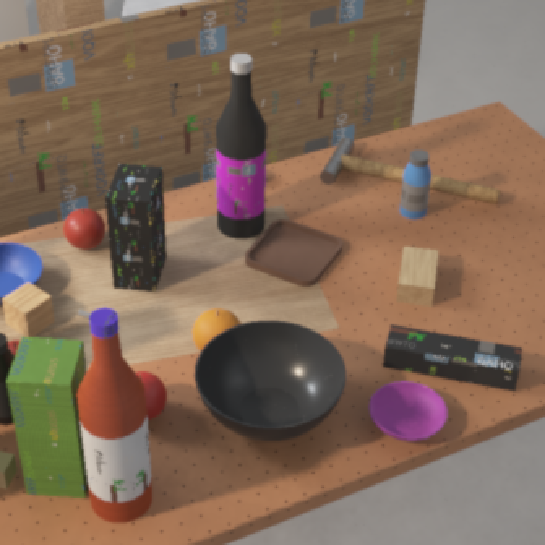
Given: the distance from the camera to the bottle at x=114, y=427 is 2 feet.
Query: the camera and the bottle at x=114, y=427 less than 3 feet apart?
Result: yes
